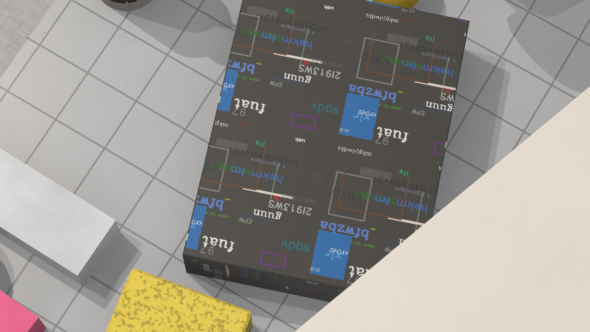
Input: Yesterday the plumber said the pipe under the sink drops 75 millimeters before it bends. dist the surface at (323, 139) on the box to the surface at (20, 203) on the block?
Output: about 218 millimeters
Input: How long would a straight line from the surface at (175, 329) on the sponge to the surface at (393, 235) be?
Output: about 163 millimeters
